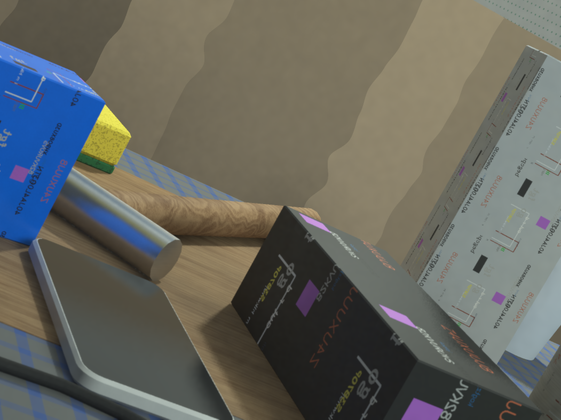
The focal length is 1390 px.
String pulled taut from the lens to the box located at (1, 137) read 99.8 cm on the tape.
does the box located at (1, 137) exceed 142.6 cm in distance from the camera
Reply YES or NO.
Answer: NO
